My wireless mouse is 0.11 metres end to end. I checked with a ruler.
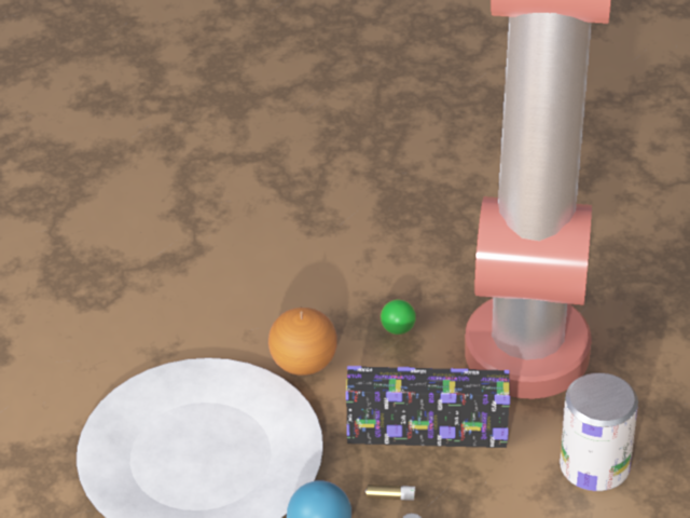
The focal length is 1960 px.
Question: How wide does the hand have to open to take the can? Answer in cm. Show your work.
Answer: Depth ≈ 202.2 cm
Endpoints: (562, 429), (633, 435)
Apparent size = √((633 − 562)² + (435 − 429)²) = 71 px
Physical size = depth × apparent size ÷ focal length = 202.2 × 71 ÷ 1960 = 7.3 cm
